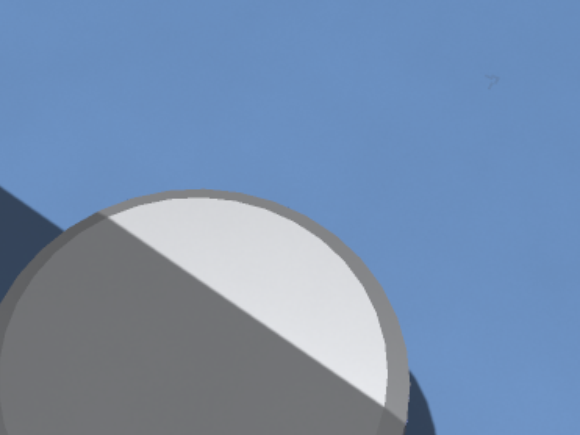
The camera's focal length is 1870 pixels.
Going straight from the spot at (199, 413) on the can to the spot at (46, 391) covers 1 inch.
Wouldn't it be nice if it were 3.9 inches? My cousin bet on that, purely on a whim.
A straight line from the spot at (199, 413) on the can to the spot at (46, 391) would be 1 inch long.
